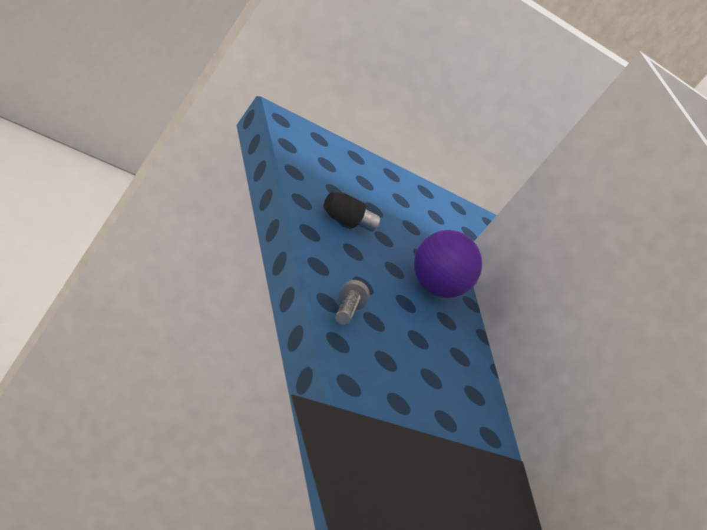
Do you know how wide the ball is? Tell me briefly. Width-wise, the ball comes in at 39 millimeters.
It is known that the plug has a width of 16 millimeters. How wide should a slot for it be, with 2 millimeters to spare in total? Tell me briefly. That comes to 18 millimeters.
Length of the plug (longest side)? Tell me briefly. The overall length of the plug works out to 36 millimeters.
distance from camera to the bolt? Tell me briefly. The bolt is at a depth of 561 millimeters.
